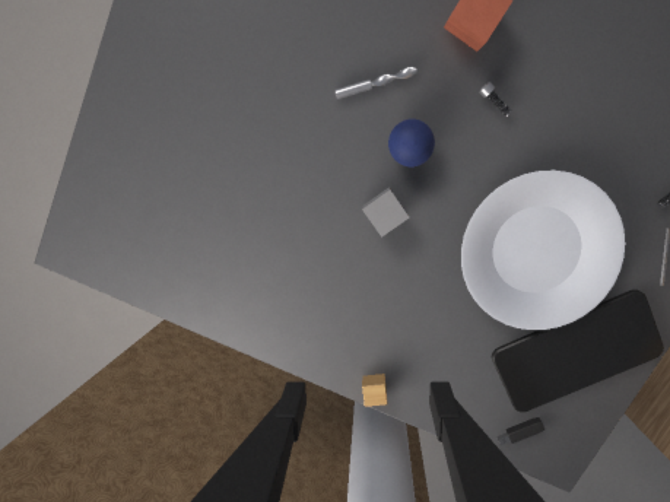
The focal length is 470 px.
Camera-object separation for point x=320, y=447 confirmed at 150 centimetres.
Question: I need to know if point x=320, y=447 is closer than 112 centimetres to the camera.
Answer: no

